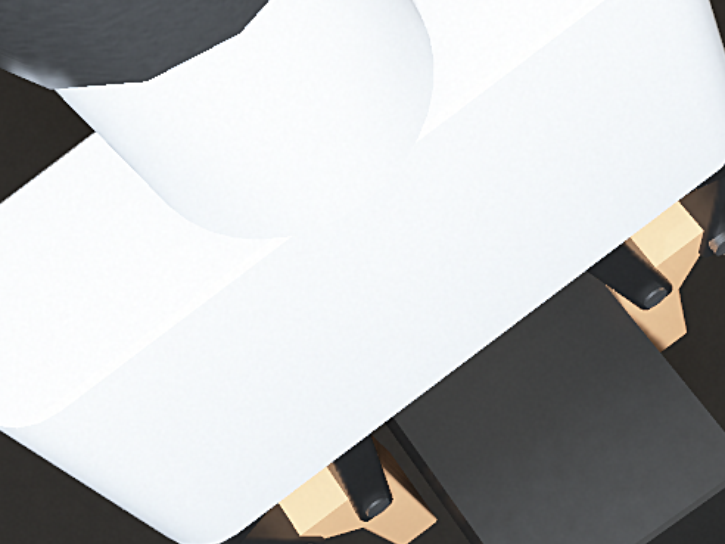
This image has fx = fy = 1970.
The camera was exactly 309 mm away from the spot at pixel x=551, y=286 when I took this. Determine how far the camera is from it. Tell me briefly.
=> The distance from the camera to the spot at pixel x=551, y=286 is 309 mm.
